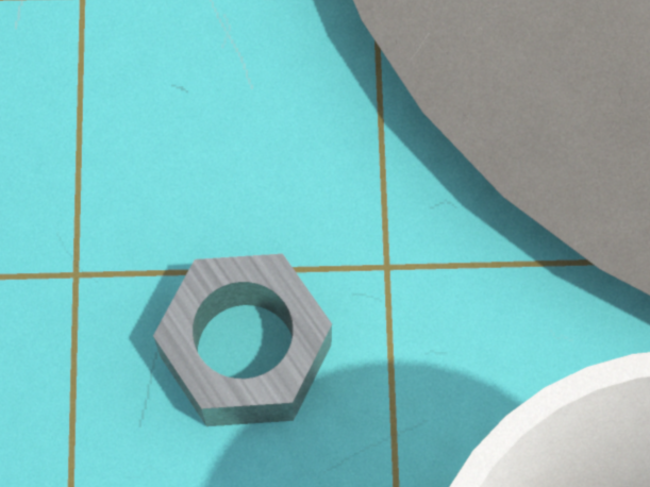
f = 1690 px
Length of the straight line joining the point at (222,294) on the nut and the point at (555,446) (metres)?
about 0.082 m
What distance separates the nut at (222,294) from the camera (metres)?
about 0.286 m
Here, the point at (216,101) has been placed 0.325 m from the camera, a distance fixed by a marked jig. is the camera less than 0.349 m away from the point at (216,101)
yes
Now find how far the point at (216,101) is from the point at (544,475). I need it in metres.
about 0.114 m
